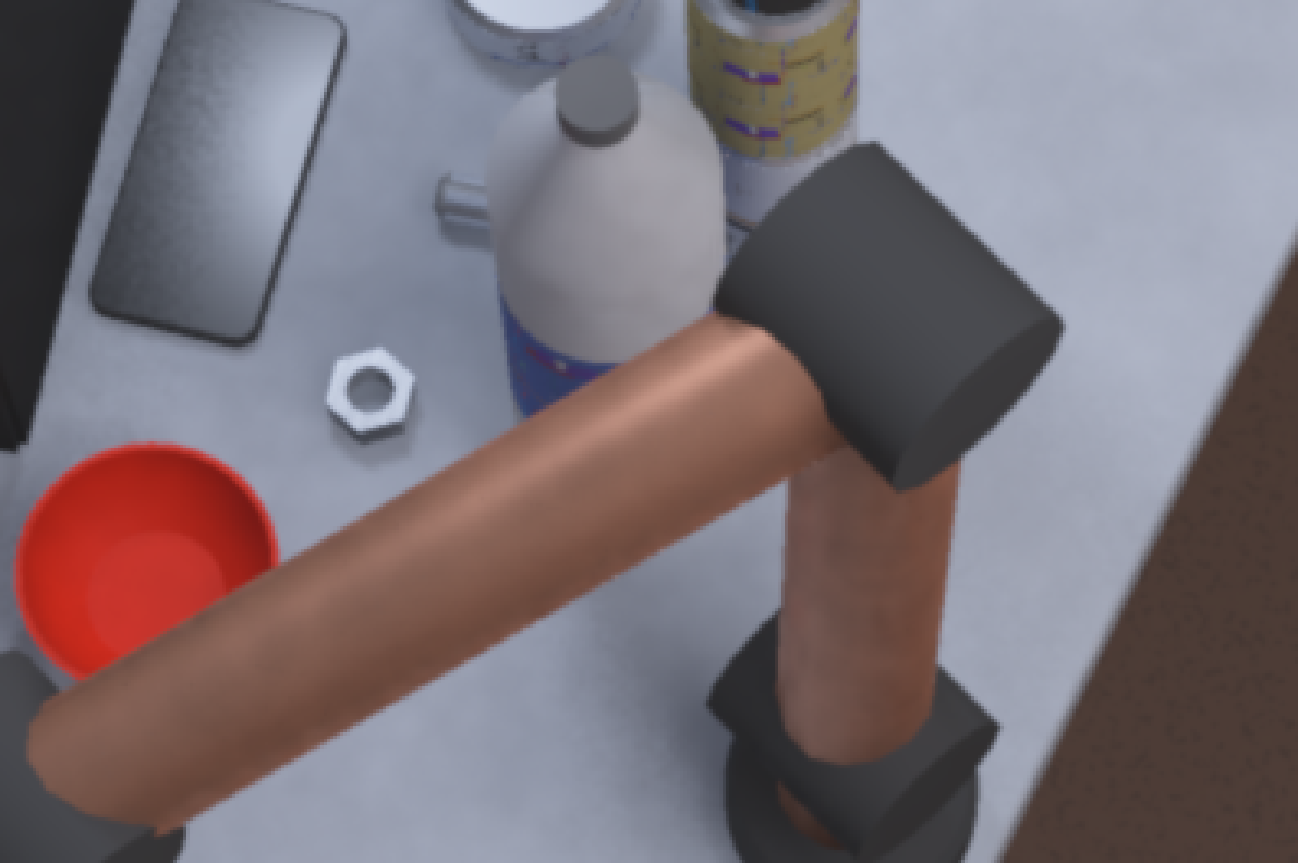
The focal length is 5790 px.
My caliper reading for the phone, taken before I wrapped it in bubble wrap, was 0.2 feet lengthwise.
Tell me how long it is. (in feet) 0.2
